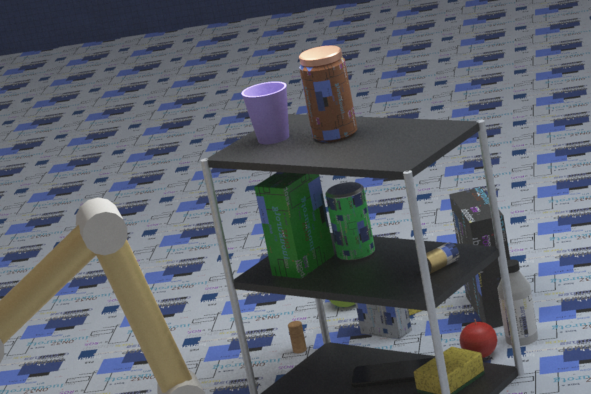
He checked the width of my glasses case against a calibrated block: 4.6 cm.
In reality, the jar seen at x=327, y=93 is 7 cm wide.
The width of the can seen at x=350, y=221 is 6 cm.
